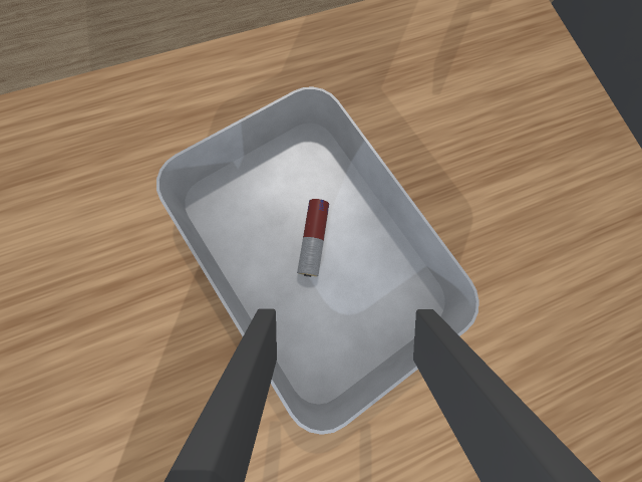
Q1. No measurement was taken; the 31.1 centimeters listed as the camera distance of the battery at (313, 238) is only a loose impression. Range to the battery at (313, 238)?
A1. about 23.4 centimeters

